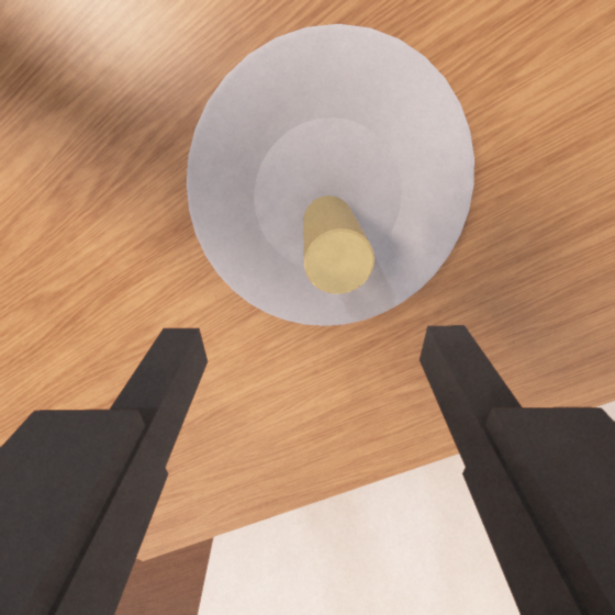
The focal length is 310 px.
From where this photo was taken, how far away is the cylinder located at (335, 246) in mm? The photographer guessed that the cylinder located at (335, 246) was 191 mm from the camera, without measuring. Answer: The camera is separated from the cylinder located at (335, 246) by 153 mm.
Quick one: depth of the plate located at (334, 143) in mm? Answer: The plate located at (334, 143) is at a depth of 197 mm.
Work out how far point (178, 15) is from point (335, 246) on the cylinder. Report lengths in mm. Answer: Going straight from point (335, 246) on the cylinder to point (178, 15) covers 154 mm.
